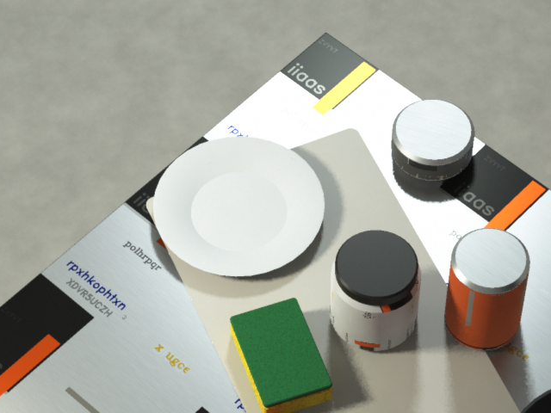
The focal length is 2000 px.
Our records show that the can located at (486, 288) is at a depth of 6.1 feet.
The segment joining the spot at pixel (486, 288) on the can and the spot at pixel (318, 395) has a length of 0.6 feet.
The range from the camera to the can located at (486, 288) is 6.1 feet.
